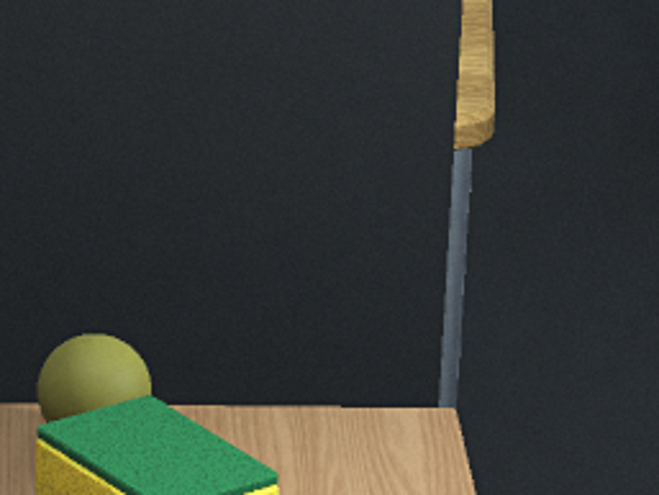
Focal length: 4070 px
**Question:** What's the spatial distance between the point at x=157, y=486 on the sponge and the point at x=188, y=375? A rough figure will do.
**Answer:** 0.3m

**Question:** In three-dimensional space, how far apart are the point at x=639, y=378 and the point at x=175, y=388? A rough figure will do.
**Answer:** 1.6m

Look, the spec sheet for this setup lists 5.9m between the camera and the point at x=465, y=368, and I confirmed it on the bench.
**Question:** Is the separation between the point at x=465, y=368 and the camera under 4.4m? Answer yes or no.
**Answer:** no

